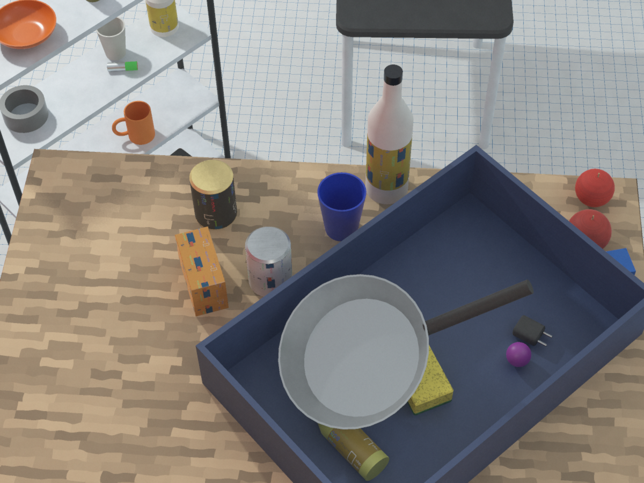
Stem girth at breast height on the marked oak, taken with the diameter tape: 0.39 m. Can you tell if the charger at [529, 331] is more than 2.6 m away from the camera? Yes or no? No.
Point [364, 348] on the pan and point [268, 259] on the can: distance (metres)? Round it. About 0.2 m.
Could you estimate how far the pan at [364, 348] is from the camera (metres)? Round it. About 1.9 m.
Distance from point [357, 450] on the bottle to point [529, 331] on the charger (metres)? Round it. About 0.4 m.
